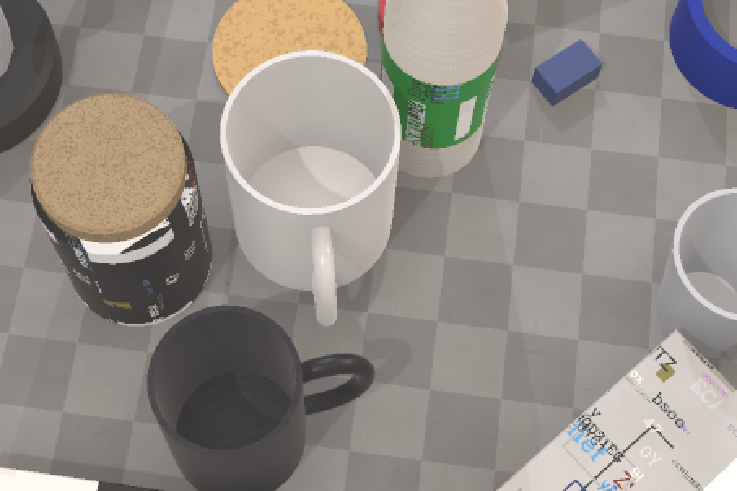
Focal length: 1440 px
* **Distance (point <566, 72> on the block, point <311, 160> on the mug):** 15 cm
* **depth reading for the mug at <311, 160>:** 82 cm
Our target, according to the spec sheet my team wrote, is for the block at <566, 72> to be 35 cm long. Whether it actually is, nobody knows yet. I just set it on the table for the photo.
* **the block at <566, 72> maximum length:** 4 cm
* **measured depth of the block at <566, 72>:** 82 cm
